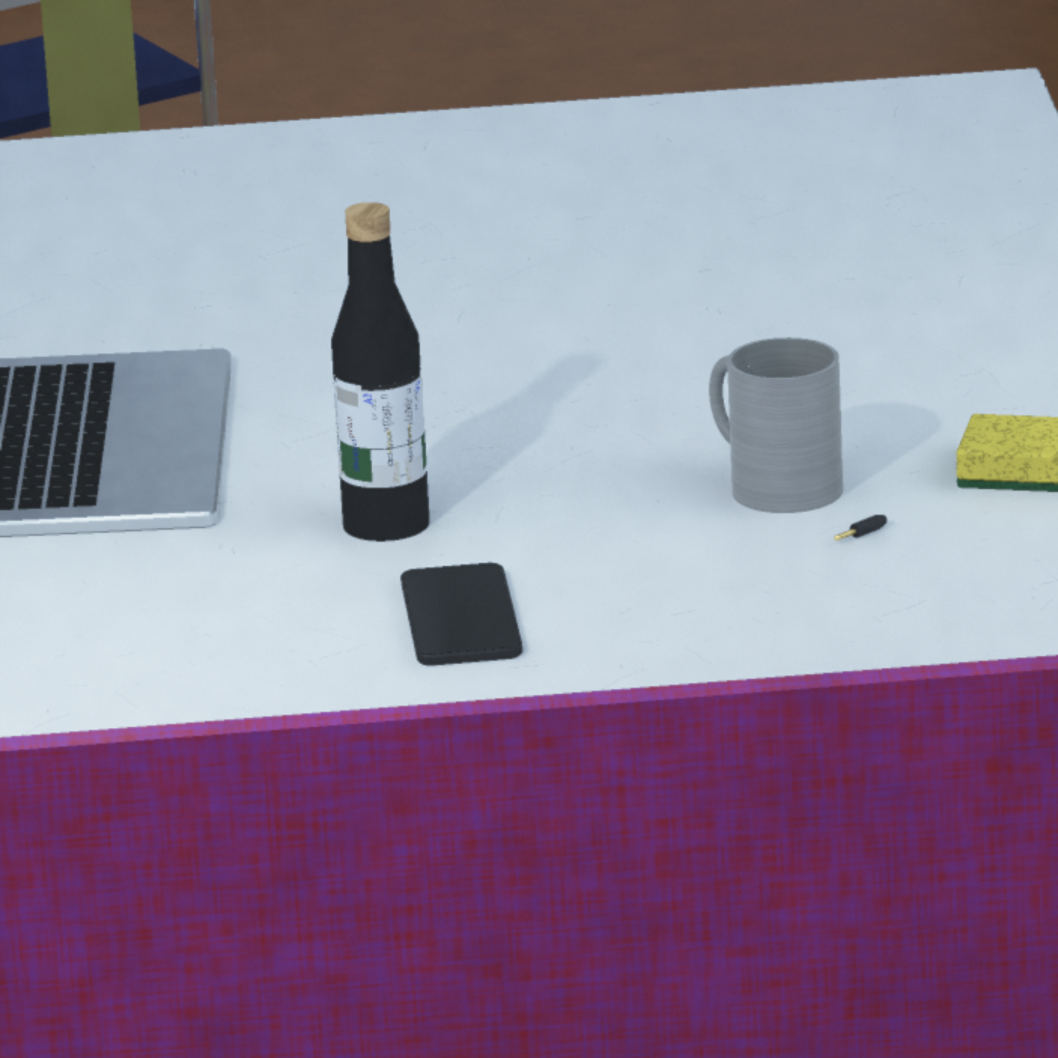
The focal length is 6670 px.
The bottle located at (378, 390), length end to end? 0.24 m or so.
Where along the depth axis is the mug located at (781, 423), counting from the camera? Estimated at 4.56 m.
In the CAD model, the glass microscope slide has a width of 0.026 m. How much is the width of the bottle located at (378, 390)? Close to 0.06 m.
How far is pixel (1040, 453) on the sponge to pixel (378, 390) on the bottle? Approximately 0.46 m.
